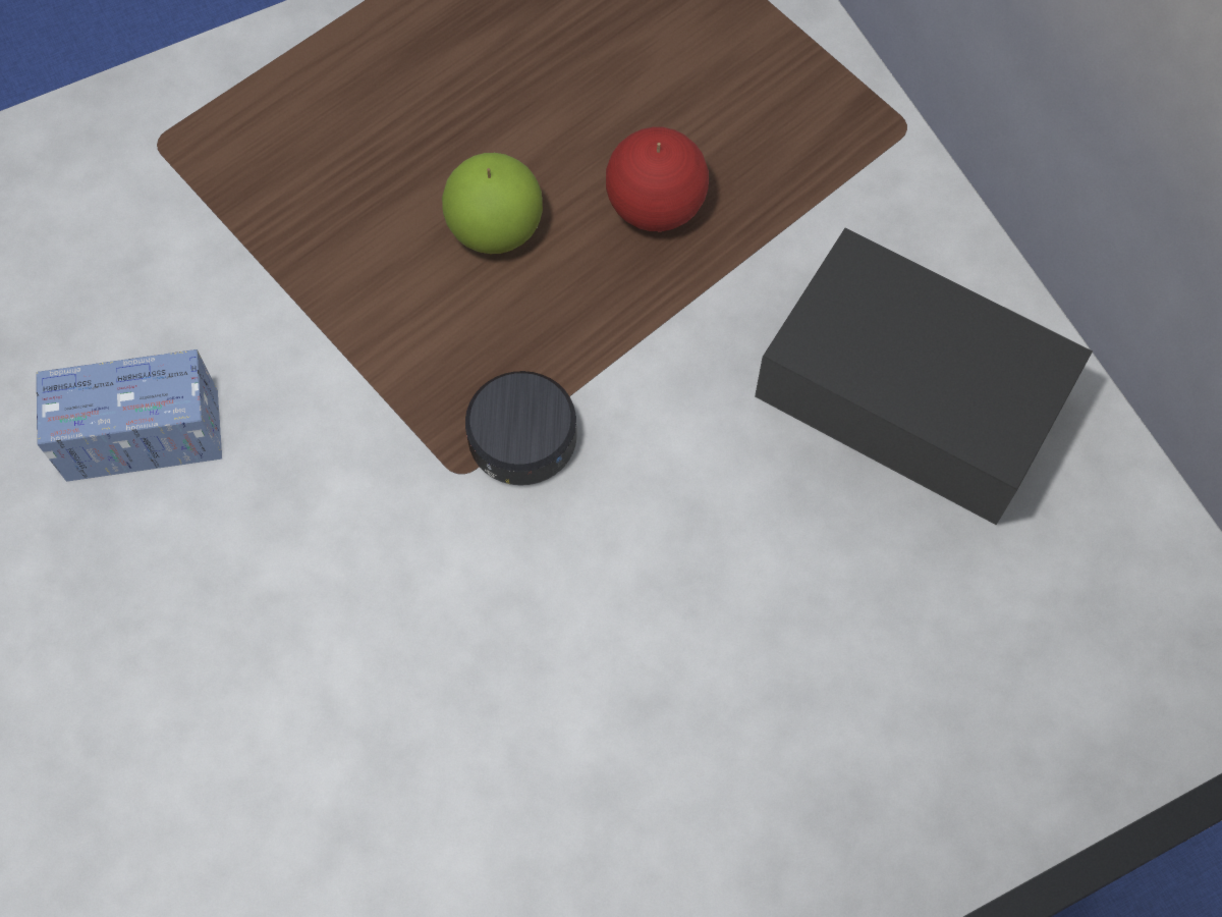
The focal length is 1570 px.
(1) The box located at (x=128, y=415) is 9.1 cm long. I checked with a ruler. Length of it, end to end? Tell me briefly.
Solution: 9.1 cm end to end.
